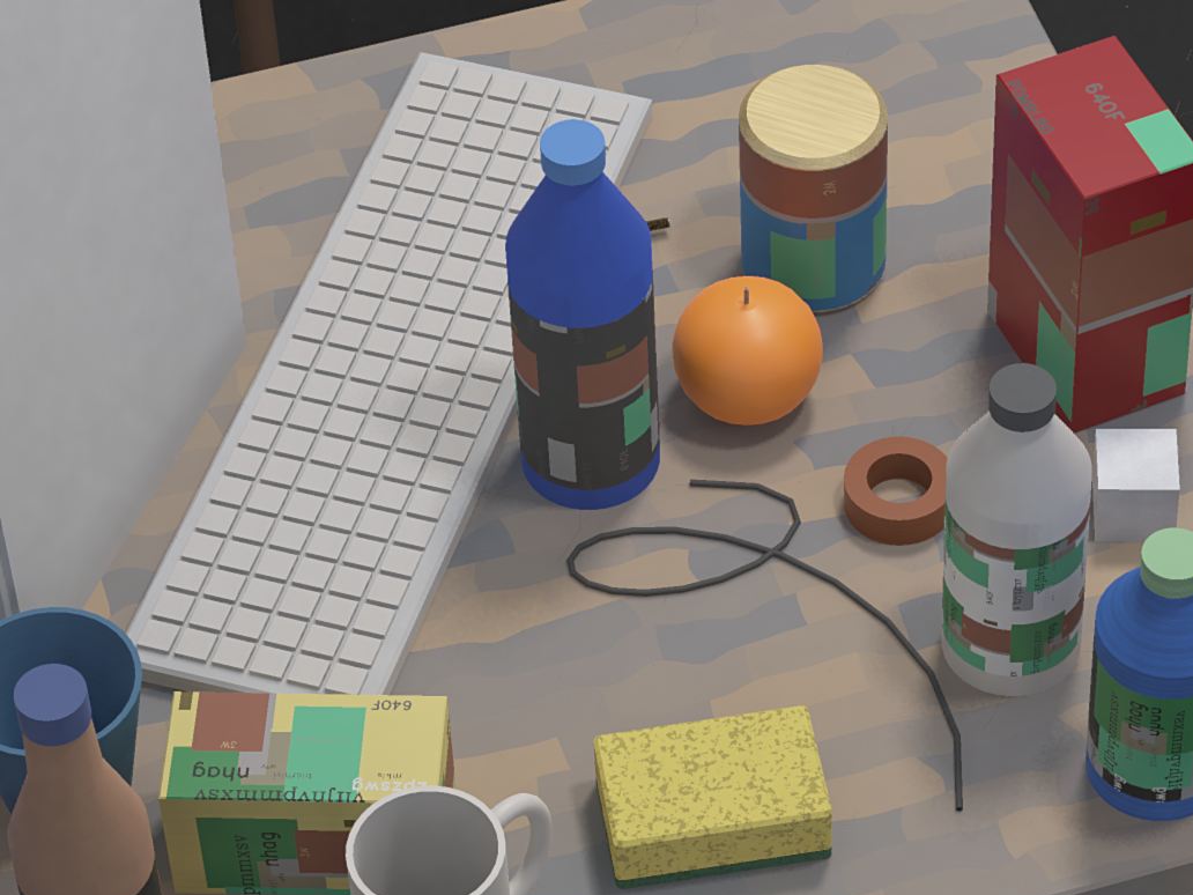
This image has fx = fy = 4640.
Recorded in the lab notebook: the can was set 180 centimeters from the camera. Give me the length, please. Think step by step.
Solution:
Depth ≈ 180.0 cm (your figure)
Edges: (813, 65), (813, 311)
Size in pixels = 311 - 65 = 246 px
True size = depth × size in pixels / focal length = 180.0 × 246 / 4640 = 9.5 cm
